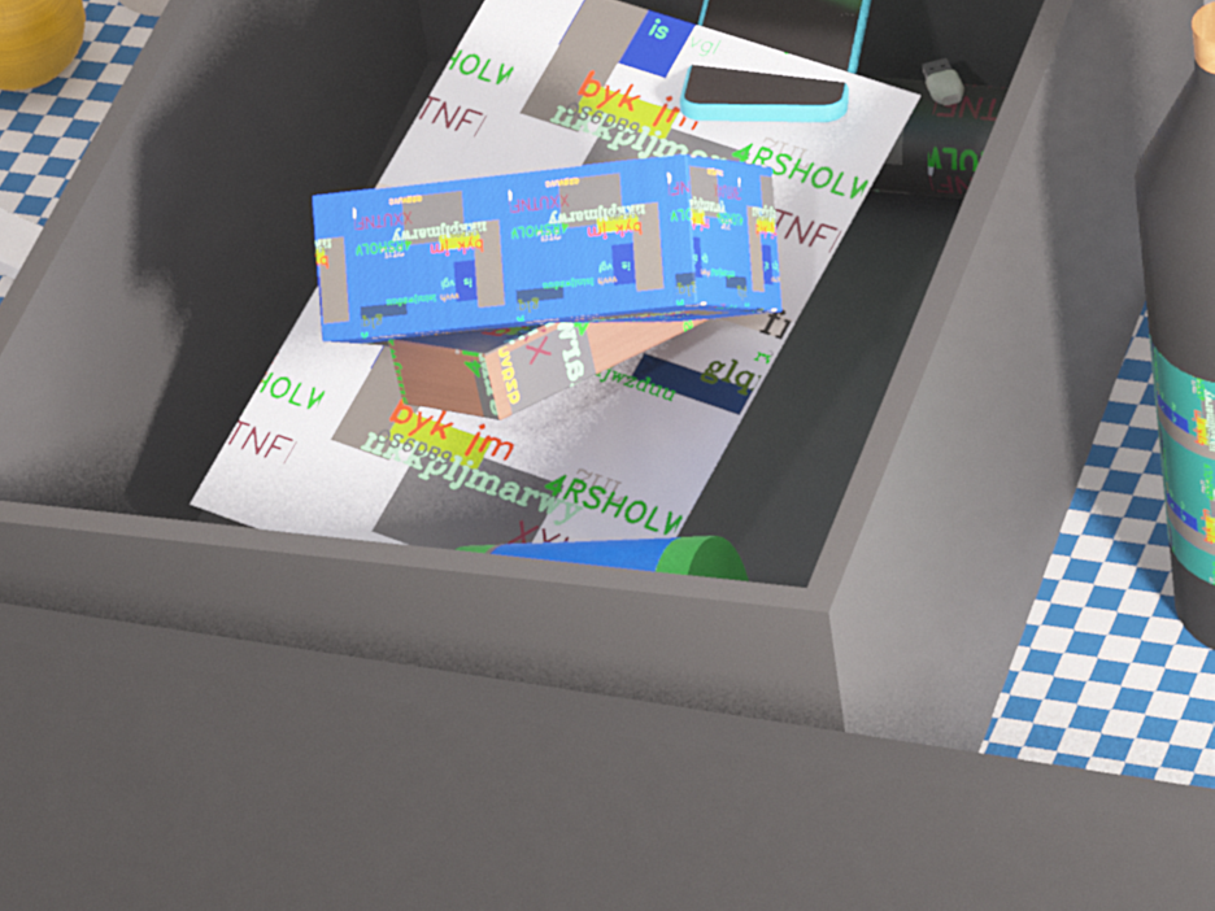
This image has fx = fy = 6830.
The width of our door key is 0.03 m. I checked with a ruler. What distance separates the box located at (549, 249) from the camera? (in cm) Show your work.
Physical span ≈ 6.3 cm
Edges: (539, 170), (552, 323)
Span in pixels = √((552 - 539)² + (323 - 170)²) = 154 px
Distance = focal length × physical span / span in pixels = 6830 × 6.3 / 154 = 279.4 cm
